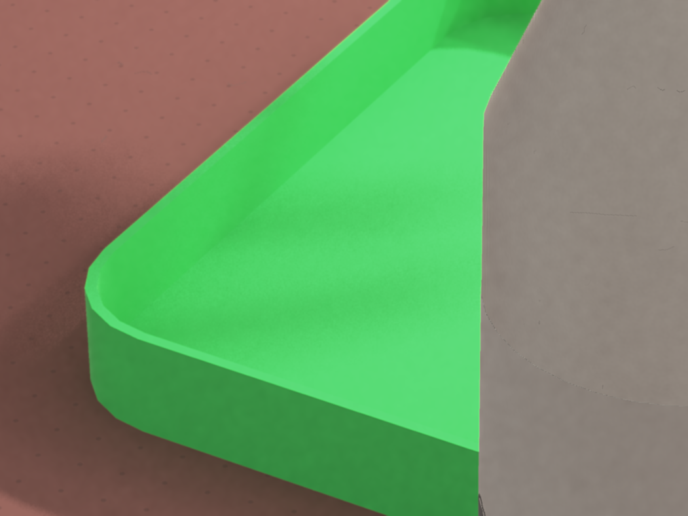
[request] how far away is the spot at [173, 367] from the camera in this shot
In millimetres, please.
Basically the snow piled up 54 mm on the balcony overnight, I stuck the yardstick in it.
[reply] 870 millimetres
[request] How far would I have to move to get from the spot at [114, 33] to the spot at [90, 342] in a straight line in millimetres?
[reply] 181 millimetres
